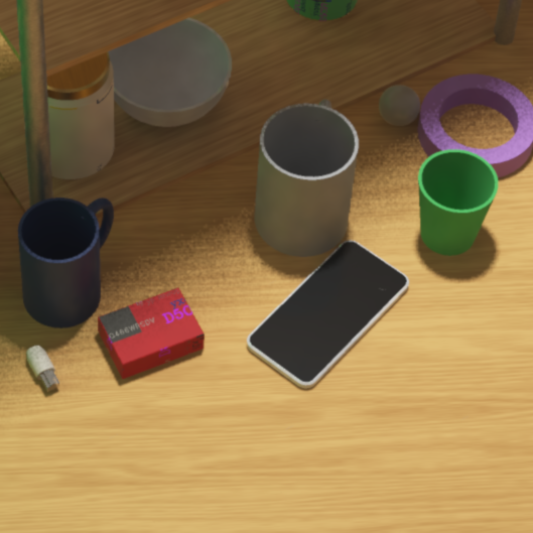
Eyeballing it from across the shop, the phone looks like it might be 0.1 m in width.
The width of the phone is 0.07 m.
